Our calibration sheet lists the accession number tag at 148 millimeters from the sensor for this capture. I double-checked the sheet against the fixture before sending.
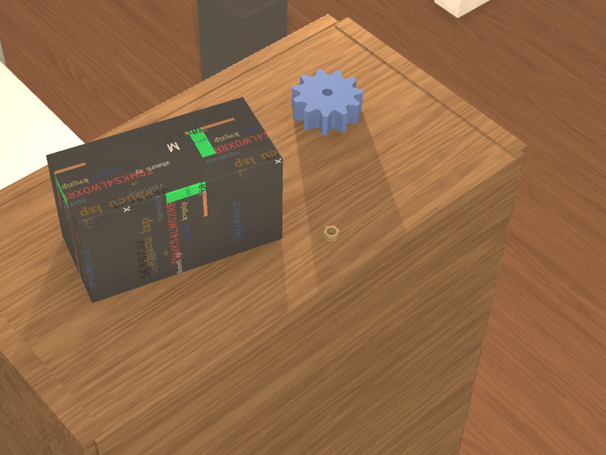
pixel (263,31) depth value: 2874 millimeters
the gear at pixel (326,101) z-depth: 859 millimeters
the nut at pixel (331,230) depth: 797 millimeters
